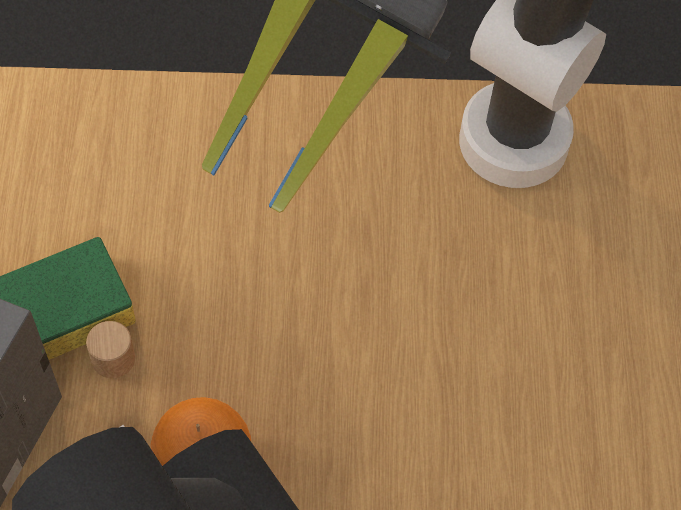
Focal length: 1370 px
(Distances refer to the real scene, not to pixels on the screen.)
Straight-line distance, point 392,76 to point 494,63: 100.6 centimeters.
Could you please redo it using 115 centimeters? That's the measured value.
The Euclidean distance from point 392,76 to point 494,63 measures 115 centimeters.
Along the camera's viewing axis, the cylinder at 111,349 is 124 centimeters out.
